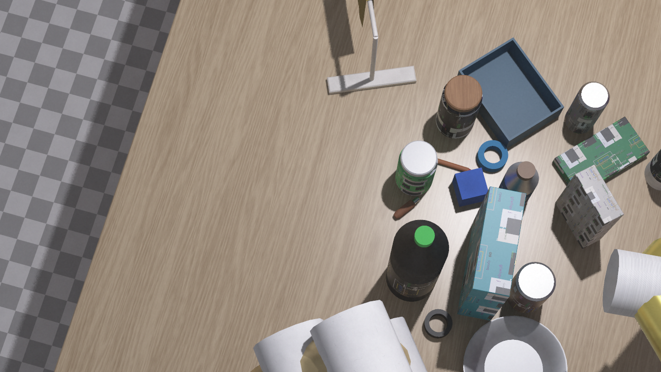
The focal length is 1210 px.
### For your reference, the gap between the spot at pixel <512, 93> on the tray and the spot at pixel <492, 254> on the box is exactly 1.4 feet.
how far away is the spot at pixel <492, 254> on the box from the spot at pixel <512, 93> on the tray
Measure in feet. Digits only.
1.4

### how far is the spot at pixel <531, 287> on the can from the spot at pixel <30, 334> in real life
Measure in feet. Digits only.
4.4

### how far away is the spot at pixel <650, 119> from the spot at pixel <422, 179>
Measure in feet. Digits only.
1.5

